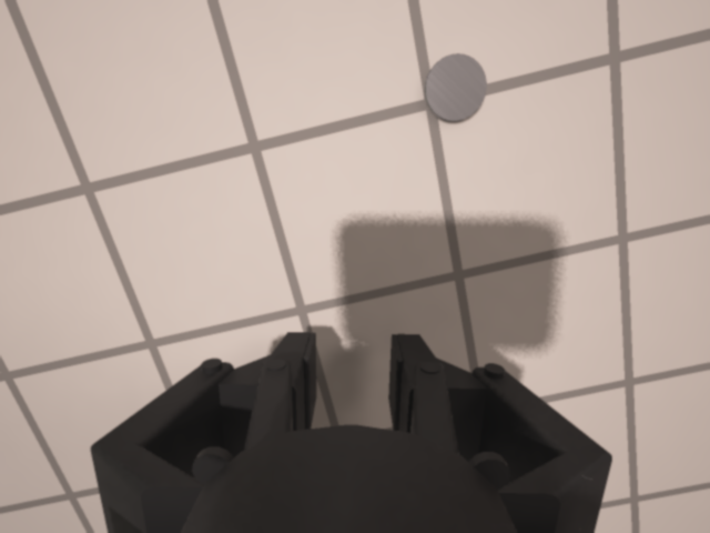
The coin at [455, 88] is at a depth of 10.4 cm.
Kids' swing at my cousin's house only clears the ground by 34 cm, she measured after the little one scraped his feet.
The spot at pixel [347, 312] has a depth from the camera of 12.3 cm.
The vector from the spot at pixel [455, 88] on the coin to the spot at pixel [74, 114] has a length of 11.5 cm.
